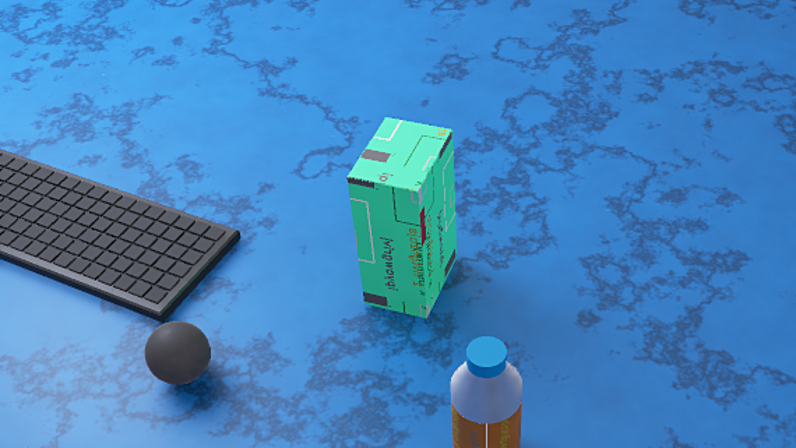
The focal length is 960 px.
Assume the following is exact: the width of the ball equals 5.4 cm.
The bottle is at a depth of 72.5 cm.
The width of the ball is 5.4 cm.
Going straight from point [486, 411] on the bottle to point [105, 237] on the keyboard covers 48 cm.
